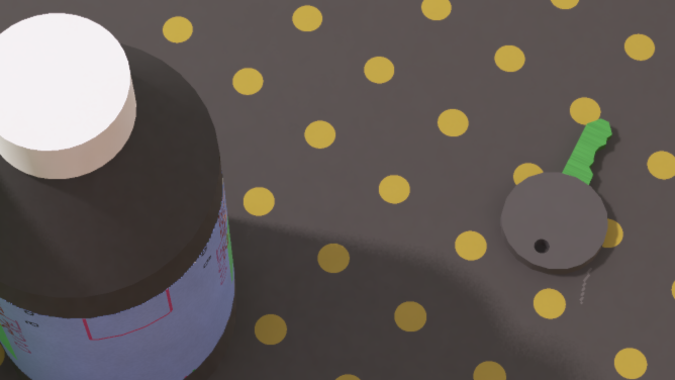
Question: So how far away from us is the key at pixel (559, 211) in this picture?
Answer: ~0.47 m.

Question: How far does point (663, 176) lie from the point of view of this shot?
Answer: ~0.48 m.

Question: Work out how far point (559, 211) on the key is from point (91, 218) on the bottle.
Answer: ~0.15 m.

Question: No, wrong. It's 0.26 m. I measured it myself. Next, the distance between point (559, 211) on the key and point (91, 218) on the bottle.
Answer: 0.26 m.

